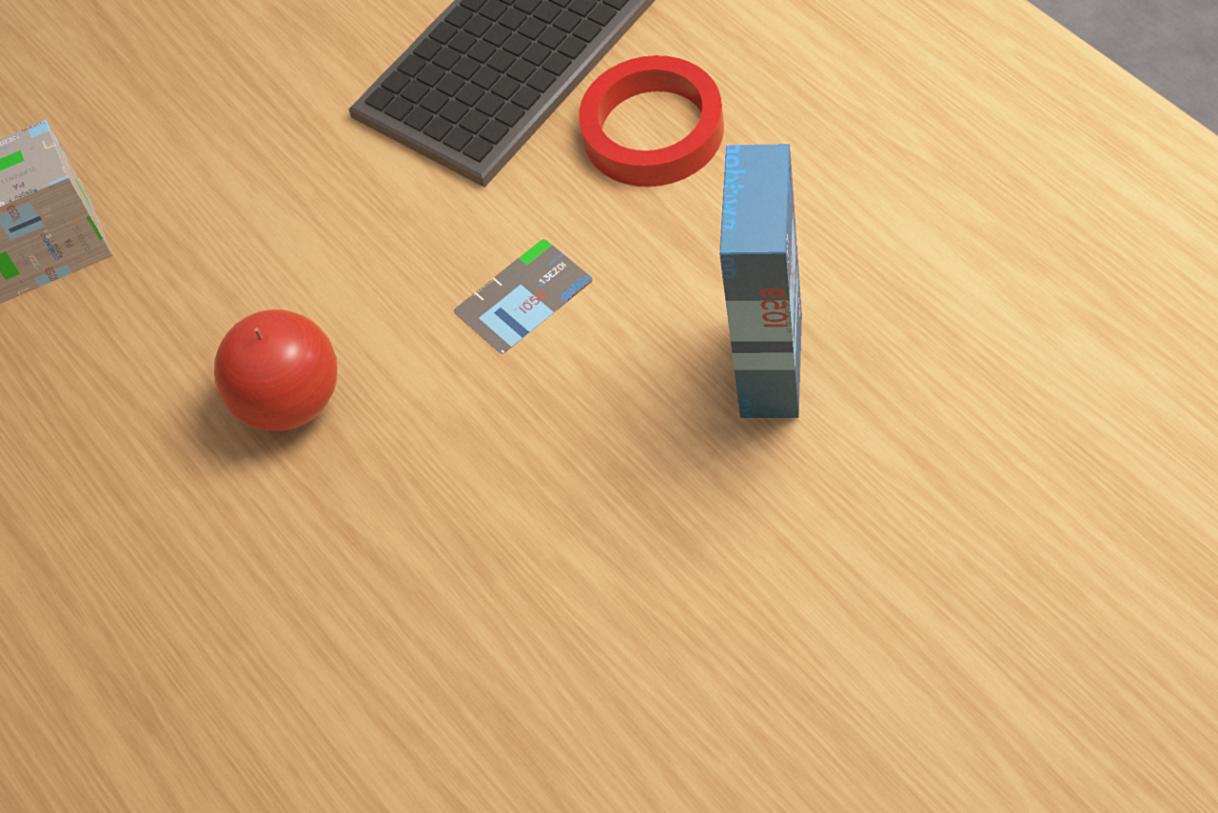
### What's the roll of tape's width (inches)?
Looks like 4 in.

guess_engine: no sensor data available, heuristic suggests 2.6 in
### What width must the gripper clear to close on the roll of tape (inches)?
I'd estimate 4 in.

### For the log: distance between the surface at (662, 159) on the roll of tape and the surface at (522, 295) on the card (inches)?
Around 5.5 in, point to point.

